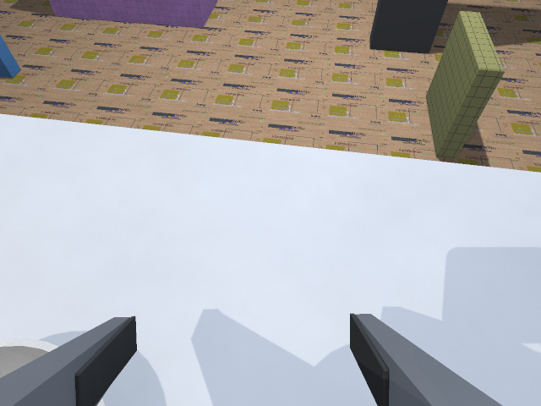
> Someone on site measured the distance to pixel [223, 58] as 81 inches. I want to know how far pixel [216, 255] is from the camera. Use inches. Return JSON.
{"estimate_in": 9.2}
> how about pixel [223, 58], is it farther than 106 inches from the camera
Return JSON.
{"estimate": false}
